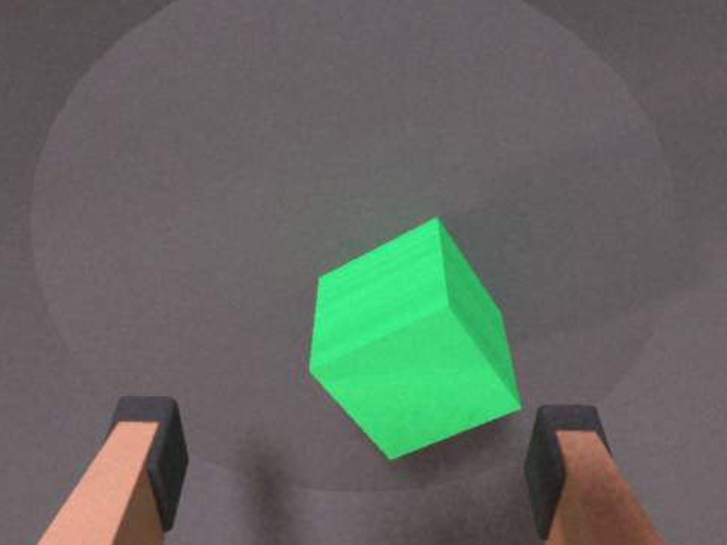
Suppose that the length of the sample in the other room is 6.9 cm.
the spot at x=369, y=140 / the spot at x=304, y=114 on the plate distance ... 1.4 cm
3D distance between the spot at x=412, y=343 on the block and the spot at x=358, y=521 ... 9.5 cm
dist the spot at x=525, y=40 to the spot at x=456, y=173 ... 2.8 cm
